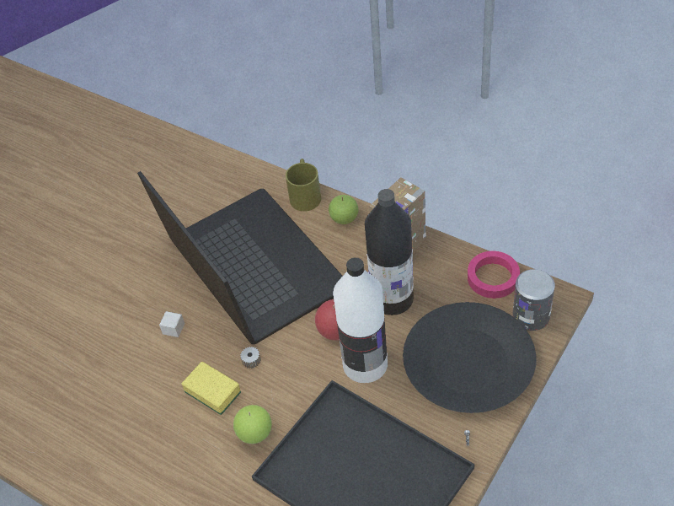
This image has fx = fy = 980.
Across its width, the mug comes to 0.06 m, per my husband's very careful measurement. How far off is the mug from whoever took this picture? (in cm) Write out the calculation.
True span: about 6.0 cm (as stated)
Edges: (287, 187), (319, 182)
Apparent span = sqrt((319 - 287)^2 + (187 - 182)^2) = 32 px
Distance = focal length * true span / apparent span = 980 * 6.0 / 32 = 183.8 cm
